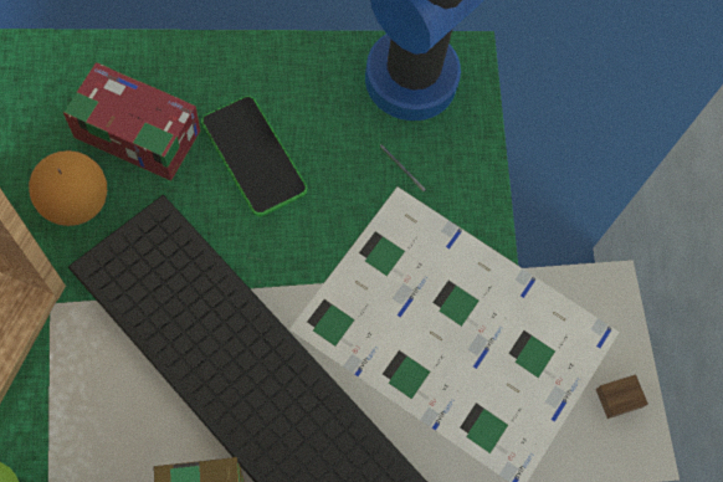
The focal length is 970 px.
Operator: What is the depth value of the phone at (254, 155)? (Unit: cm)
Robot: It's roughly 111.3 cm from the lens.
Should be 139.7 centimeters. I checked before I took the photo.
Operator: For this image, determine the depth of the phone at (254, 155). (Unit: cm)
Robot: 139.7 cm.
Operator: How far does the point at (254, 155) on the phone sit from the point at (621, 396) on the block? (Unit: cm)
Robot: It comes to 60.9 cm.
